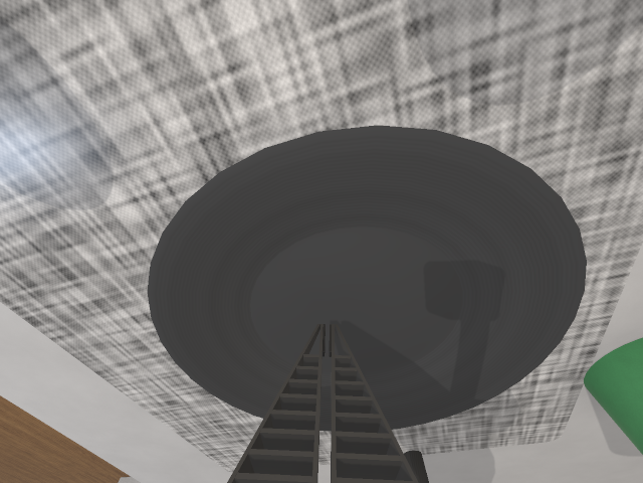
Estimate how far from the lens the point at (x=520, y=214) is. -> ~10.7cm
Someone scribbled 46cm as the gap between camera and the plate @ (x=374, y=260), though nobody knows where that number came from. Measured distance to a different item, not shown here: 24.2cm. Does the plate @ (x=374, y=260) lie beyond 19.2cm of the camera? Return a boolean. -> false
